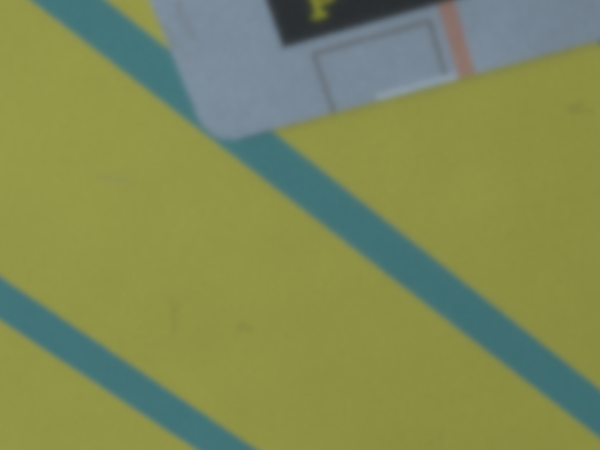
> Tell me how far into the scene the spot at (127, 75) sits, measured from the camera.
0.099 metres.
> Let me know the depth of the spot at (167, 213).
0.104 metres.
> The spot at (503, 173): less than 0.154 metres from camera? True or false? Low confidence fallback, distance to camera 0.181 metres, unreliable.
True.
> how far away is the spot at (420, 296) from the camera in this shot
0.102 metres.
